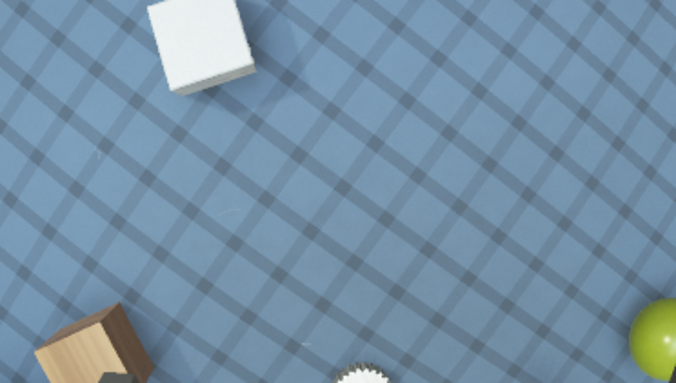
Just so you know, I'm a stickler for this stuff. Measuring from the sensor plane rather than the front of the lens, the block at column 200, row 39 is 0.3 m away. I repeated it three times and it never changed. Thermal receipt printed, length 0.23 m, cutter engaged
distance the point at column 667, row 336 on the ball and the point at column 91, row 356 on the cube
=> 0.309 m
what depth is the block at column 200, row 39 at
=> 0.3 m
